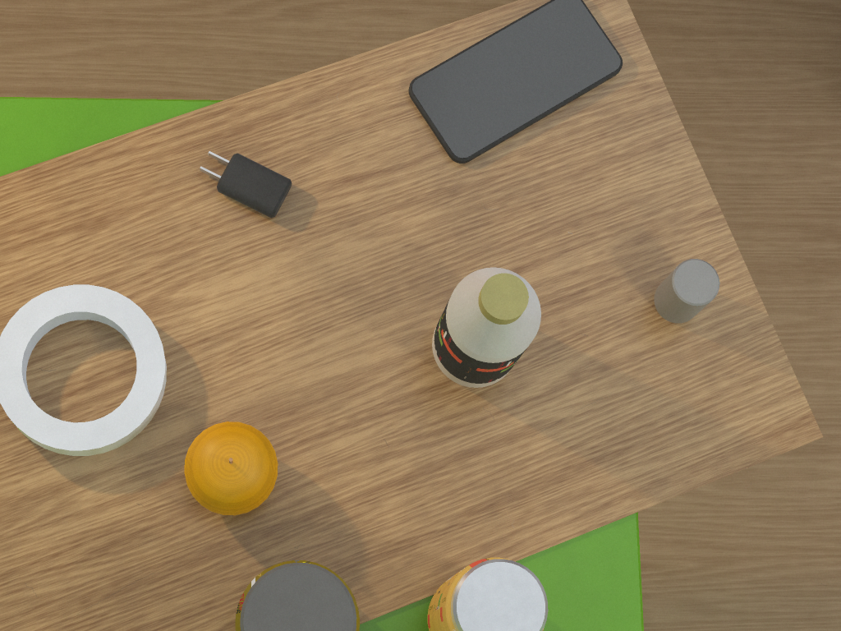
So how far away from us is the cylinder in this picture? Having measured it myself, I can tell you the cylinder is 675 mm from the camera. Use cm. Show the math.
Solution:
Distance ≈ 67.5 cm (your figure)
So the depth is 67.5 cm.
